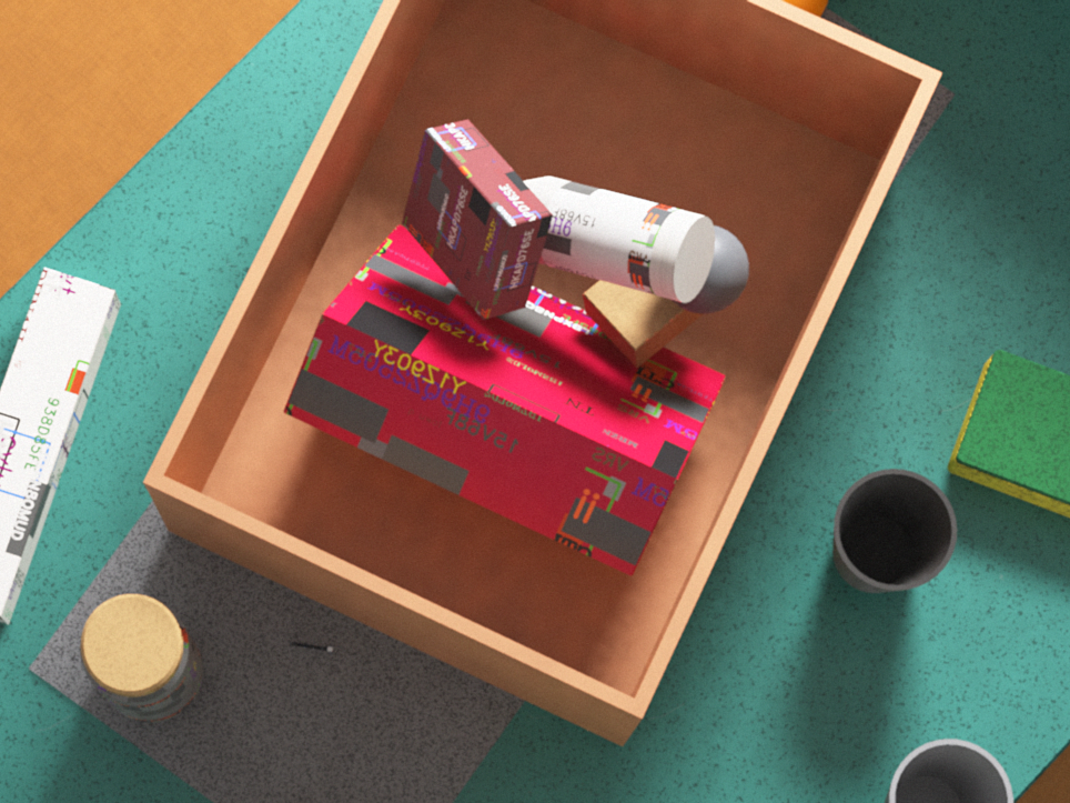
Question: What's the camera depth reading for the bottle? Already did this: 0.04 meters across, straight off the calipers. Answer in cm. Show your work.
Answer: Physical span ≈ 4.0 cm (as stated)
Opposite edges: (602, 280), (624, 196)
Span in the image = sqrt((624 - 602)^2 + (280 - 196)^2) = 87 px
Focal length ≈ 3170 px
Depth = focal length * physical span / span in the image = 3170 * 4.0 / 87 = 145.7 cm
